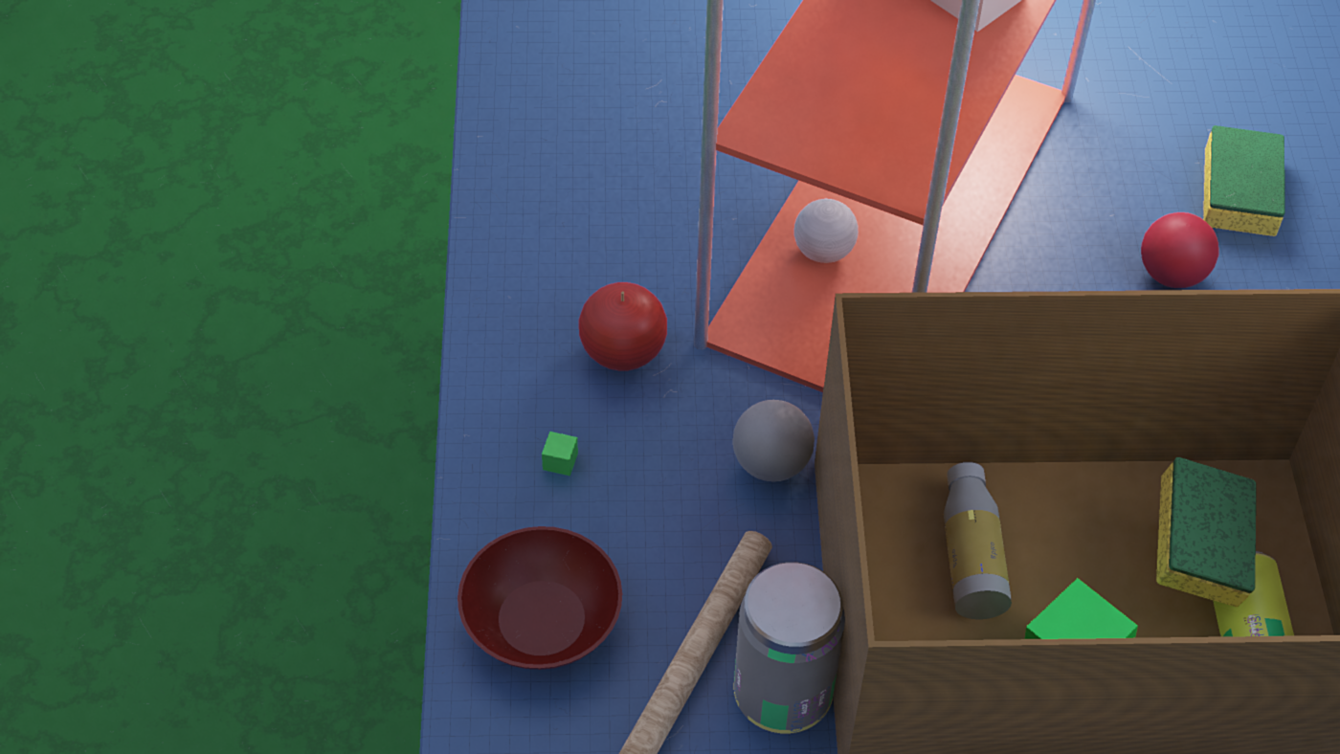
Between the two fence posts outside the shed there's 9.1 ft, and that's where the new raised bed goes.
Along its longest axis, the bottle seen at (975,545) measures 0.4 ft.
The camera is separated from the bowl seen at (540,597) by 5.2 ft.
